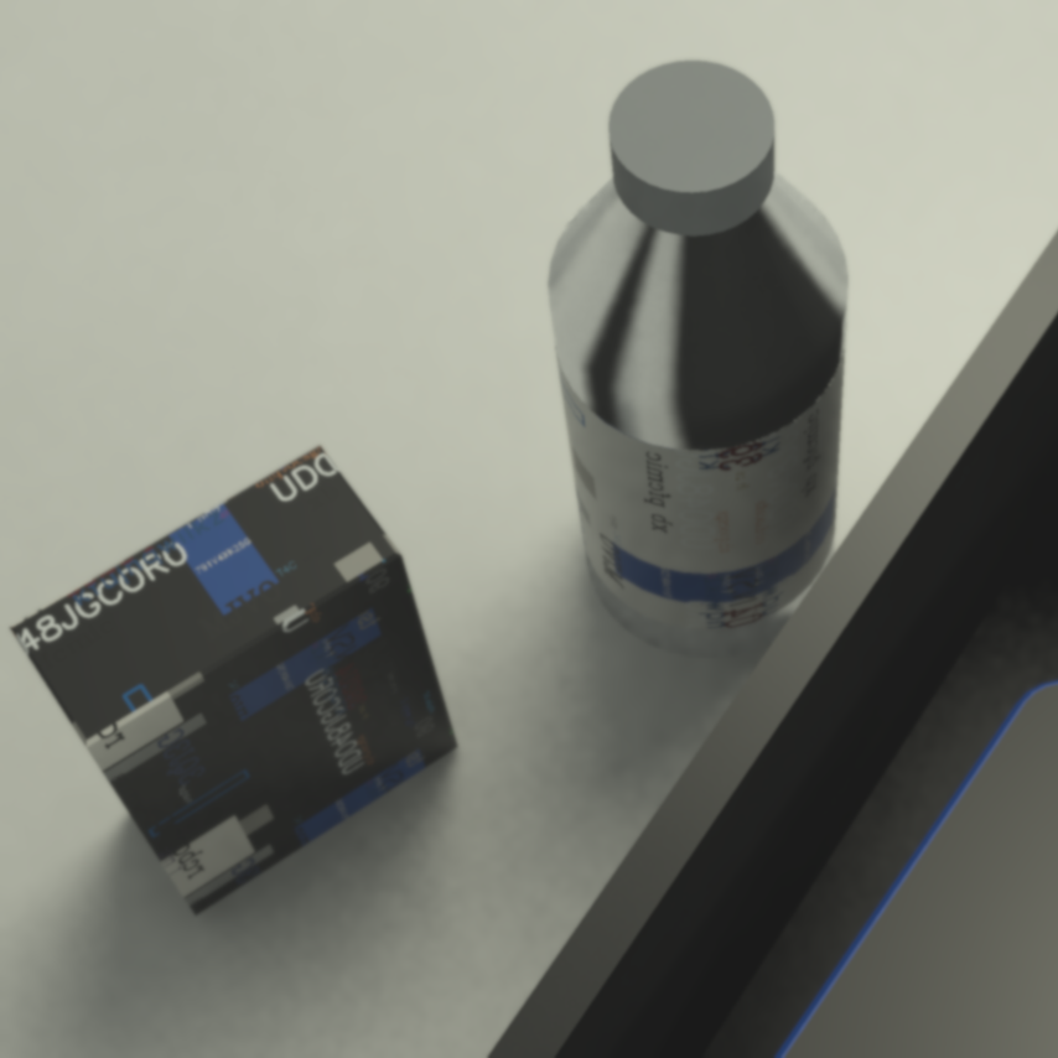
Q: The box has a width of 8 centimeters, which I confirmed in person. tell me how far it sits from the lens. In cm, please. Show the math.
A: Actual span = 8.0 cm (as stated)
Edges: (101, 771), (407, 575)
Span in pixels = √((407 − 101)² + (771 − 575)²) = 363 px
Focal length ≈ 2310 px
Depth = focal length × actual span ÷ span in pixels = 2310 × 8.0 ÷ 363 = 50.9 cm
